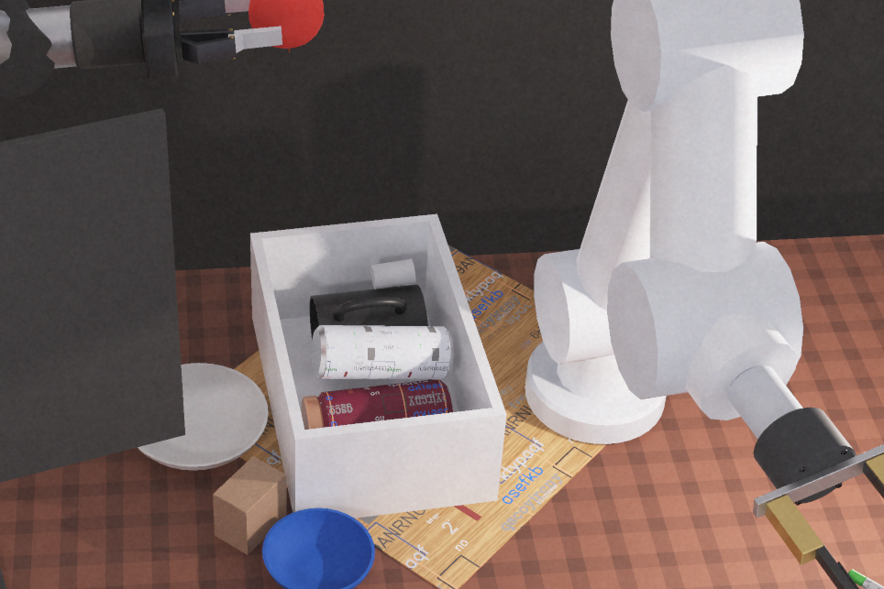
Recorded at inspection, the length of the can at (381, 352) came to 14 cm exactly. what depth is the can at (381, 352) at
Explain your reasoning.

Actual size ~ 14.0 cm (as stated)
Opposite edges: (312, 352), (452, 352)
Size in pixels = 452 - 312 = 140 px
Focal length ~ 1790 px
Depth = focal length * actual size / size in pixels = 1790 * 14.0 / 140 = 179.0 cm
